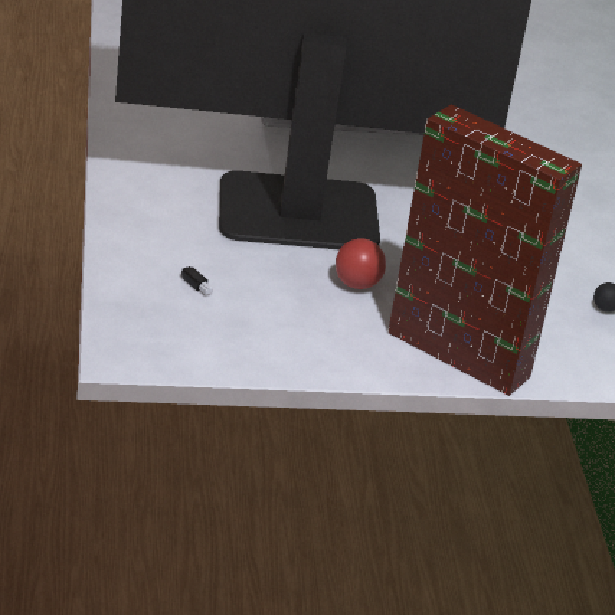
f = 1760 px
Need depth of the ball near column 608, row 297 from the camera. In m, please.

2.35 m

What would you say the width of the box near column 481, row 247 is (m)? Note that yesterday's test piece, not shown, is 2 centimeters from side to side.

0.19 m

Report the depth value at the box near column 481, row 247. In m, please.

2.11 m

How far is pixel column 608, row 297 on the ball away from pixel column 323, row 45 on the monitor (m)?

0.5 m

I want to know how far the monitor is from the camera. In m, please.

2.27 m

